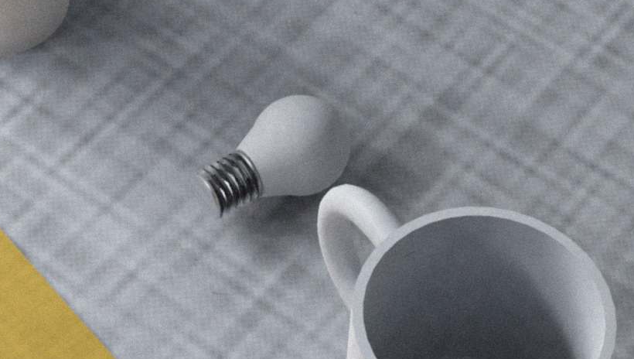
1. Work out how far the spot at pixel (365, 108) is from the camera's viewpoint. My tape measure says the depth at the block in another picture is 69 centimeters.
70 centimeters
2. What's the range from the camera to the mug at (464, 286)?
61 centimeters
